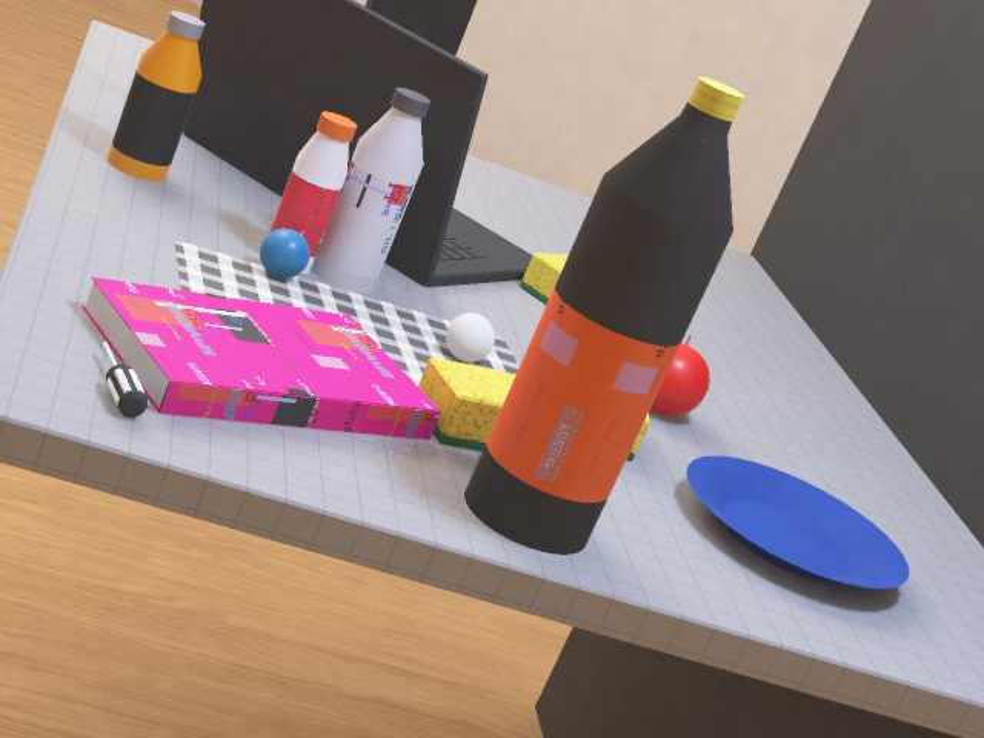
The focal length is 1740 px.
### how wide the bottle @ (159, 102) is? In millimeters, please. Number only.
52

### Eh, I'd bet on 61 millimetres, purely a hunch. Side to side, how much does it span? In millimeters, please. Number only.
52

